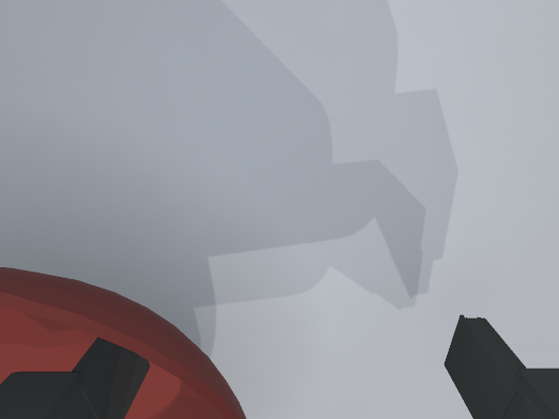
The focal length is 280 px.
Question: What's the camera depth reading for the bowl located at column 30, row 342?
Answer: ~9.1 centimeters

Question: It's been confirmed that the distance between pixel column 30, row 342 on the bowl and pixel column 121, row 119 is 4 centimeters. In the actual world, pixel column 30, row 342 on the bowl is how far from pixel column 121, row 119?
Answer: 4 centimeters

